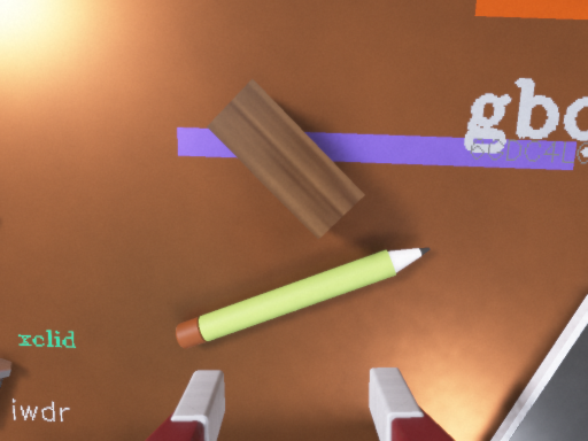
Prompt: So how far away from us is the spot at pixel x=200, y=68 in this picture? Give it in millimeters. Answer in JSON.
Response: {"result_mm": 174}

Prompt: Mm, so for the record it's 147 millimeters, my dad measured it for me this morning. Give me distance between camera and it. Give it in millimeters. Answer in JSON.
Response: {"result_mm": 147}

